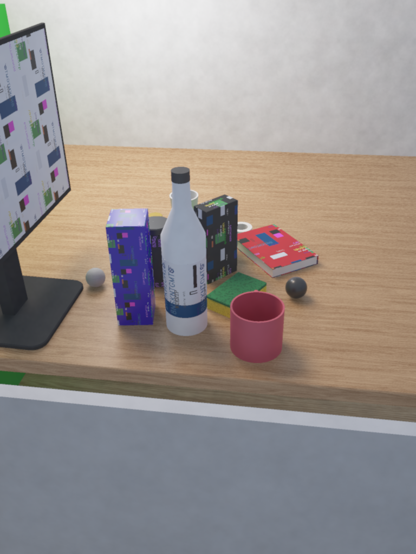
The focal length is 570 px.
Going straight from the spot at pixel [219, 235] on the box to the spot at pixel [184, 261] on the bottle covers 21 centimetres.
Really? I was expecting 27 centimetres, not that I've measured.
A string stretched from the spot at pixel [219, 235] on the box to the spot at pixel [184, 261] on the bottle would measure 21 centimetres.
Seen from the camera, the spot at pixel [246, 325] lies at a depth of 92 centimetres.
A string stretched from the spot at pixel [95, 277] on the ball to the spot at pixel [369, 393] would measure 57 centimetres.
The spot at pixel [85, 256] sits 127 centimetres from the camera.
